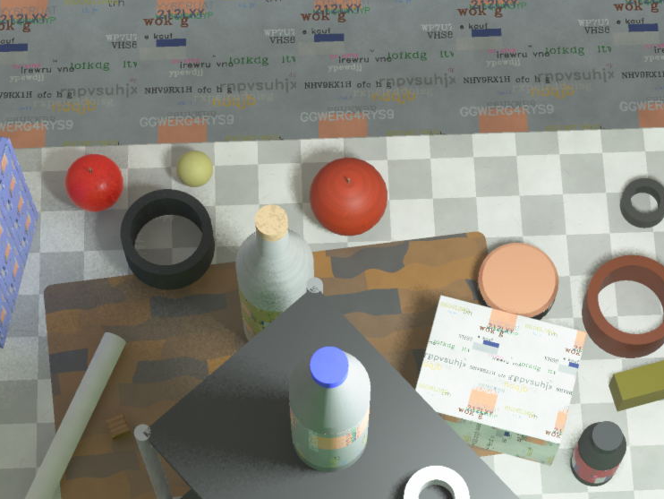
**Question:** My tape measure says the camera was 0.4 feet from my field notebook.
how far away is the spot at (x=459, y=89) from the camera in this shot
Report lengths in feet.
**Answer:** 10.1 feet.

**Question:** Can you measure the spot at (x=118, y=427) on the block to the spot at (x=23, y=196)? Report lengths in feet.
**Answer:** 0.8 feet.

